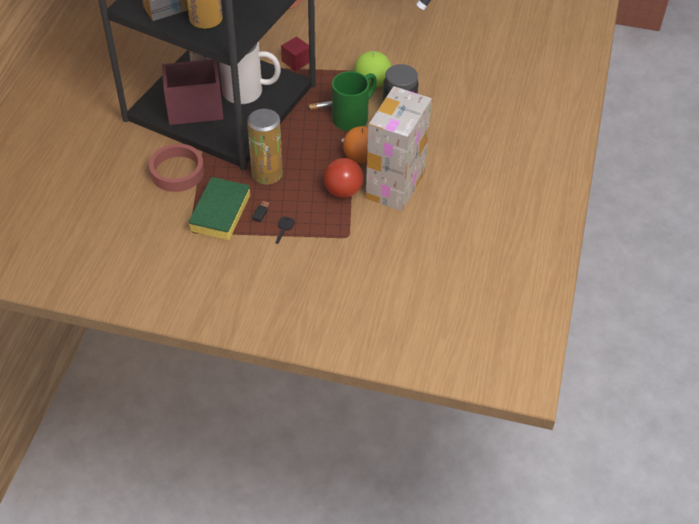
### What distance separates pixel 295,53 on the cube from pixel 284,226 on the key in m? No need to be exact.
The 3D distance between pixel 295,53 on the cube and pixel 284,226 on the key comes to 0.4 meters.

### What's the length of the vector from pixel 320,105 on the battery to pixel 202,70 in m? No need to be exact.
Measured point to point, pixel 320,105 on the battery and pixel 202,70 are 0.2 meters apart.

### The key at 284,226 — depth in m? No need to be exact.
Seen from the camera, the key at 284,226 lies at a depth of 1.8 meters.

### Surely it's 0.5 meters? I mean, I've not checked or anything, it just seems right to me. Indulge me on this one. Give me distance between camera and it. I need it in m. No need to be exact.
The key at 284,226 sits 1.8 meters from the camera.

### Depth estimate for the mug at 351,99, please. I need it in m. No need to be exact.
The distance between the lens and the mug at 351,99 is 1.9 meters.

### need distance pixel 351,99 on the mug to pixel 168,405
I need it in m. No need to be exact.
From pixel 351,99 on the mug to pixel 168,405 it is 0.9 meters.

